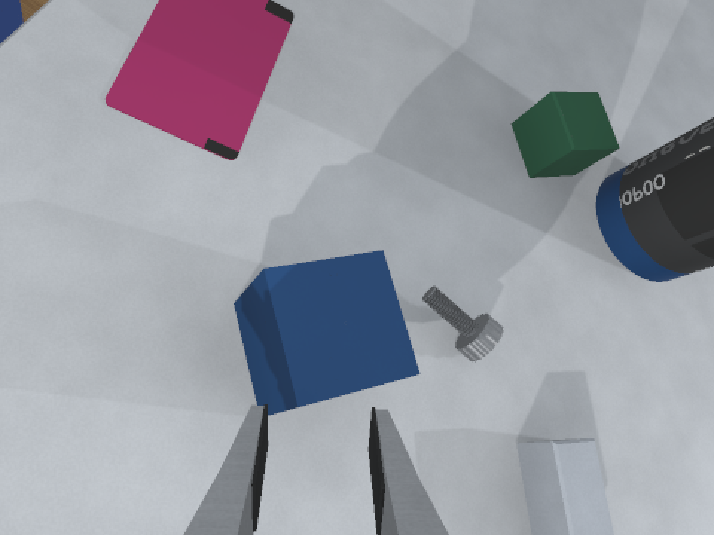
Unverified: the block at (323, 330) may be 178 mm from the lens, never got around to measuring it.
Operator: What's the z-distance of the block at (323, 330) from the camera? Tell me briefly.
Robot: The block at (323, 330) has a depth from the camera of 173 mm.
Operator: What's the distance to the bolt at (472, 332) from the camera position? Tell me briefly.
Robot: In camera coordinates, the bolt at (472, 332) has a depth of 232 mm.
